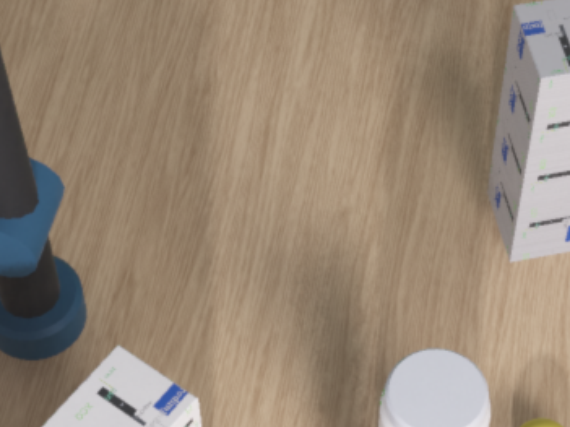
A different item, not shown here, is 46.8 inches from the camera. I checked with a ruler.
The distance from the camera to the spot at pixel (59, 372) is 47.6 inches.
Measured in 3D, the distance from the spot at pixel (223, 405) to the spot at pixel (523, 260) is 9.4 inches.
